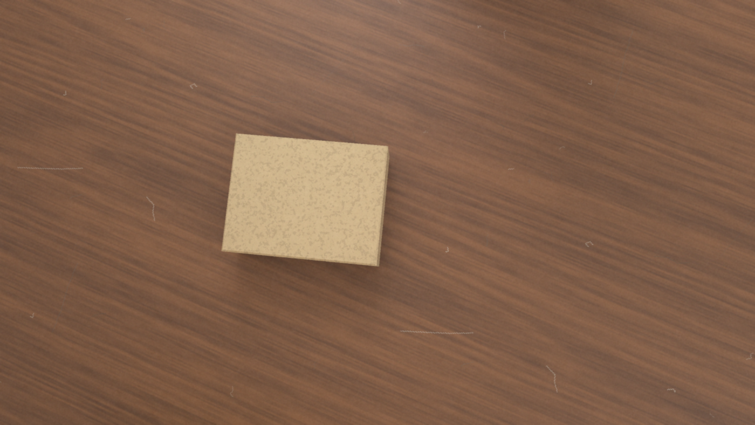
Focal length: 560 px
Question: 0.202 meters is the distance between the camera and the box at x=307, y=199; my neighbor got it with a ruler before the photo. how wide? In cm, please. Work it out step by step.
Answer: Depth ≈ 20.2 cm, as given
Opposite edges: (228, 191), (384, 206)
Size in the image = sqrt((384 - 228)^2 + (206 - 191)^2) = 157 px
Physical size = depth * size in the image / focal length = 20.2 * 157 / 560 = 5.7 cm
